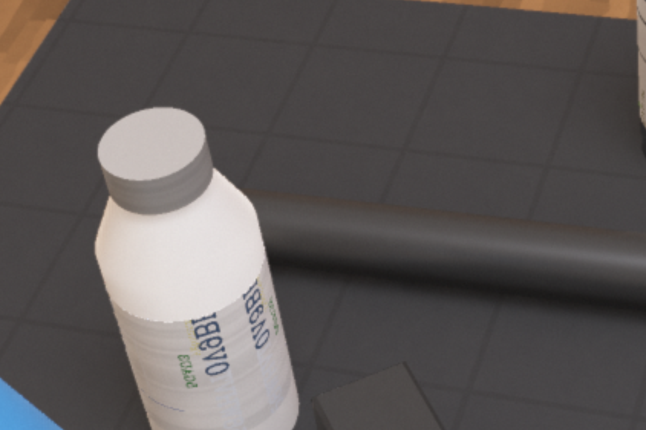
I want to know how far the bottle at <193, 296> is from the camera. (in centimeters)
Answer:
around 51.3 cm
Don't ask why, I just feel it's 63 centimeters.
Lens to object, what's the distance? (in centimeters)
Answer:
around 51.3 cm
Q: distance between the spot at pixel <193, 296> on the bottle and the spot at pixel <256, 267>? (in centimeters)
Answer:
around 2.3 cm
